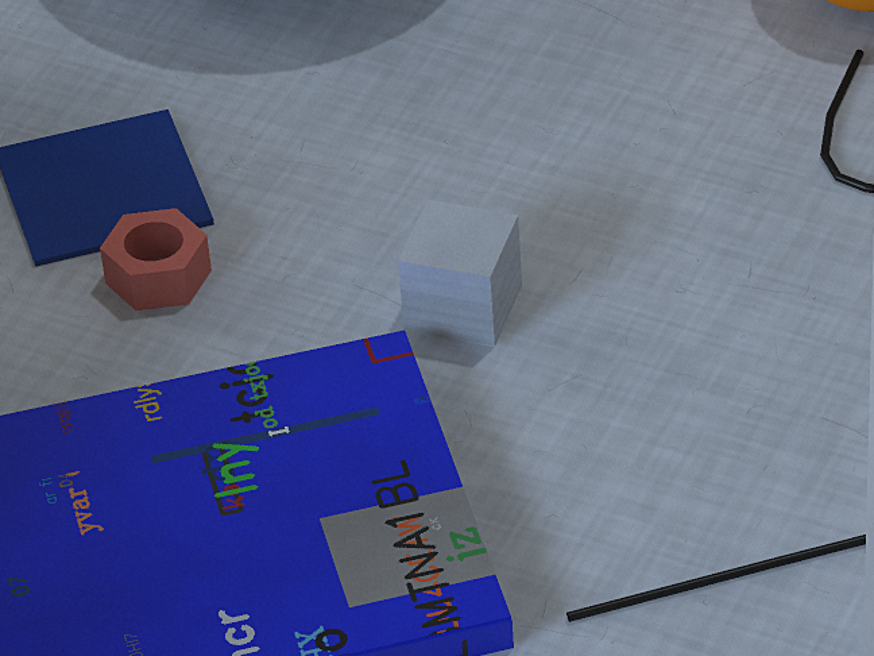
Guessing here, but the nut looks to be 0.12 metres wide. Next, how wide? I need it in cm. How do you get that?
Depth ≈ 138.8 cm
Opposite edges: (103, 266), (208, 252)
Span in pixels = √((208 - 103)² + (266 - 252)²) = 106 px
Focal length ≈ 4000 px
True span = depth × span in pixels / focal length = 138.8 × 106 / 4000 = 3.7 cm
